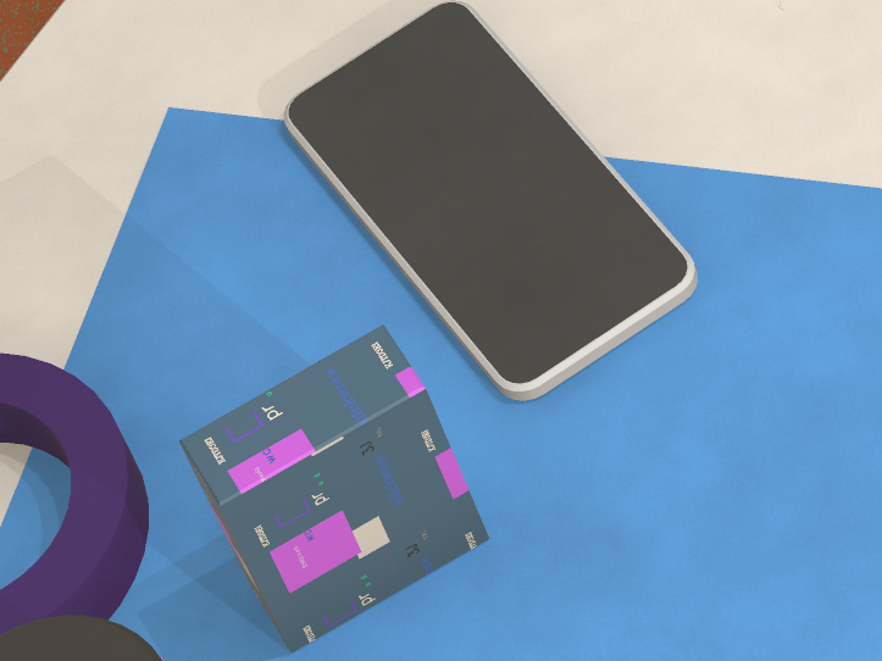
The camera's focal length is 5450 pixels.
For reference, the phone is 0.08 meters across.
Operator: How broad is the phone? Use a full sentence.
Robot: The width across the phone works out to 0.08 meters.
